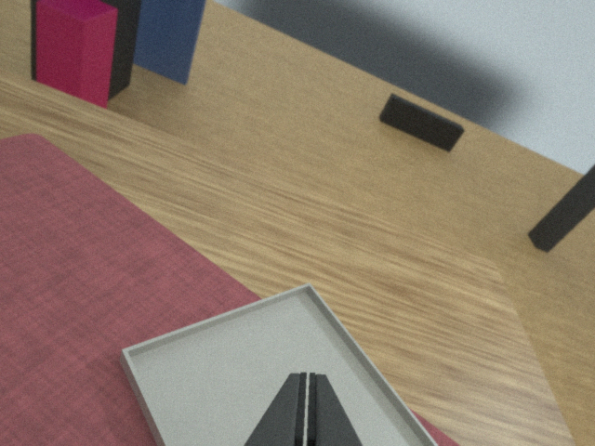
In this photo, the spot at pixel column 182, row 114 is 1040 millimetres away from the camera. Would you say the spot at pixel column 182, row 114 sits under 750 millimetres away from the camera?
No.
